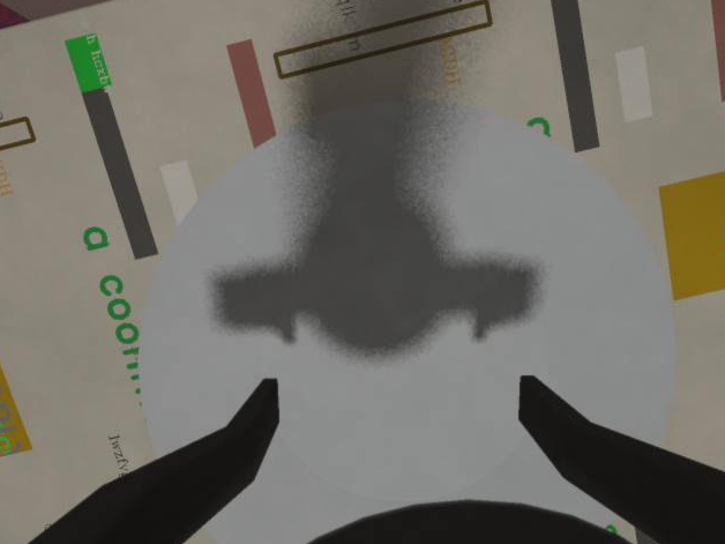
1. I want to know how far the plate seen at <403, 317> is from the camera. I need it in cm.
18
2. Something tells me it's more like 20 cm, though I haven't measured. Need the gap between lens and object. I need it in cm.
18
